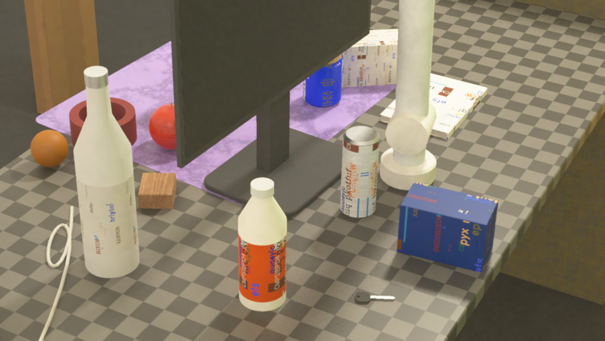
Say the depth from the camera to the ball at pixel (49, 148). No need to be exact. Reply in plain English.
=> Seen from the camera, the ball at pixel (49, 148) lies at a depth of 1.8 m.
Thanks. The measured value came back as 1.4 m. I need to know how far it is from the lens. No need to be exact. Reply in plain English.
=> The ball at pixel (49, 148) sits 1.4 m from the camera.
